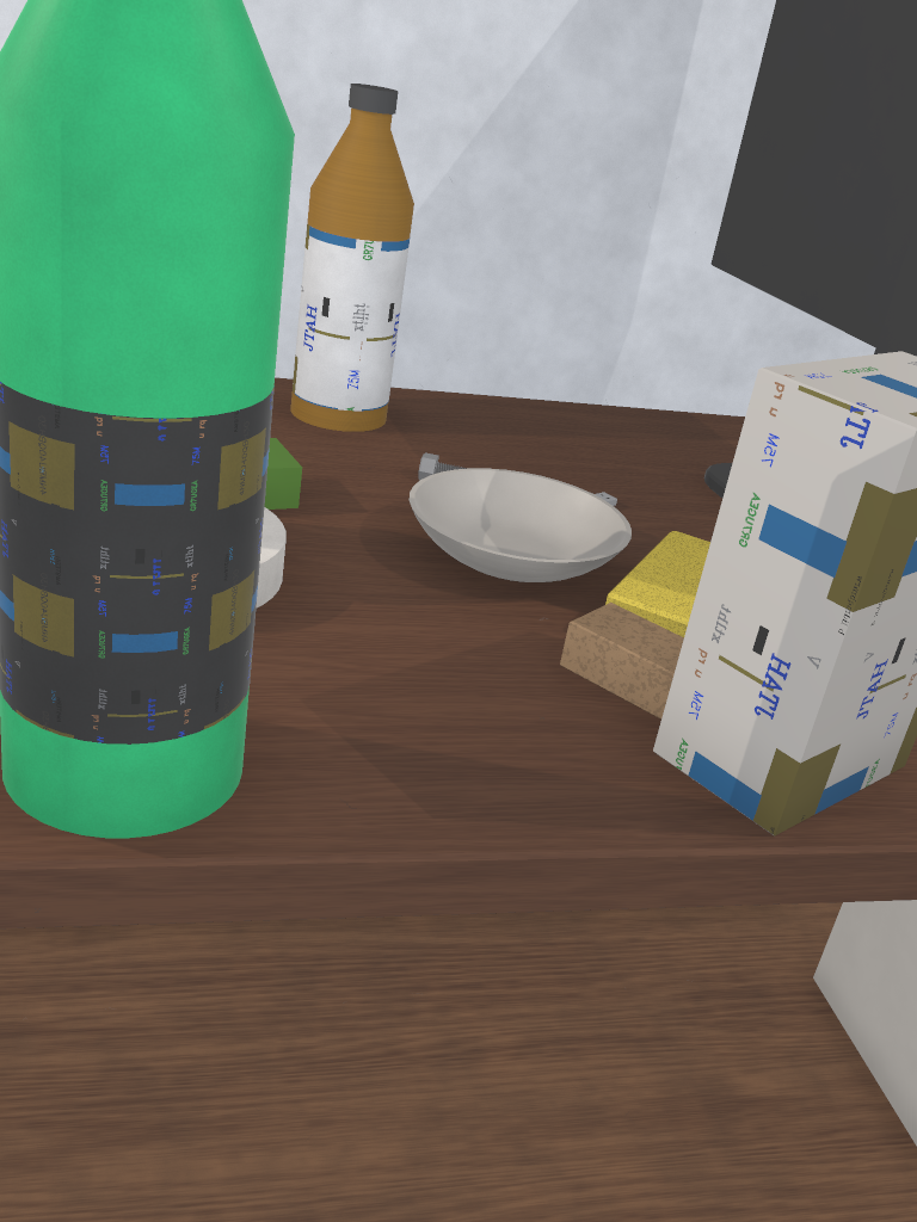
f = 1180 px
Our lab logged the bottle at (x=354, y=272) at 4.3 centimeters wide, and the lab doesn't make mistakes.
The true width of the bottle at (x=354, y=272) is 4.3 centimeters.
